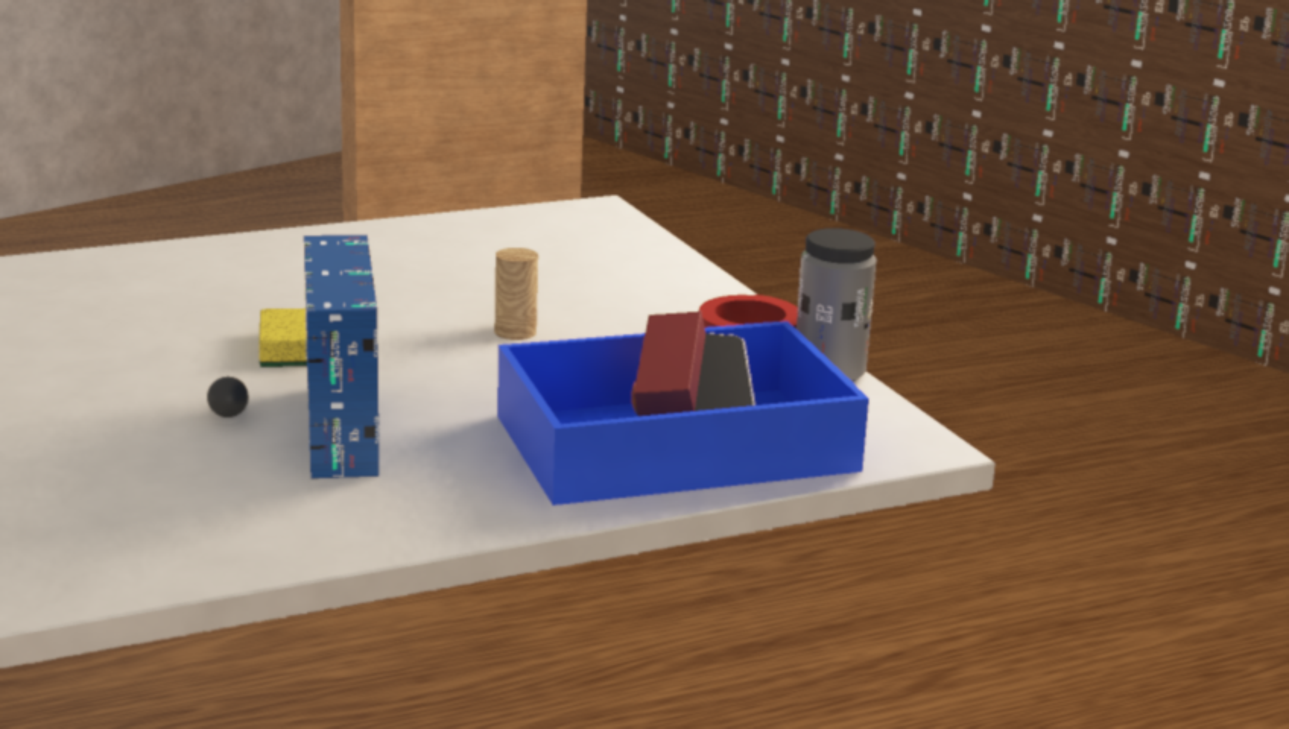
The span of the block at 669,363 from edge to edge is 0.06 m.
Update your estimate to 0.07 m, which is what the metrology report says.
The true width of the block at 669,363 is 0.07 m.
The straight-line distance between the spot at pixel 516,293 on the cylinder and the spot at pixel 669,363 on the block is 0.39 m.
